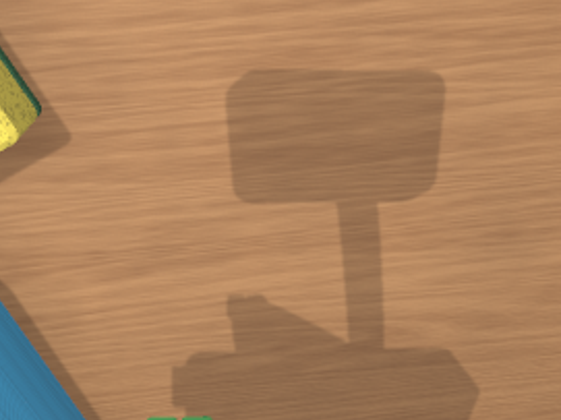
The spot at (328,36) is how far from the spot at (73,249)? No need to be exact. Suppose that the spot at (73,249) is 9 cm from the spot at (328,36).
9 cm.

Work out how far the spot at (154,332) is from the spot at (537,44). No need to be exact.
13 cm.

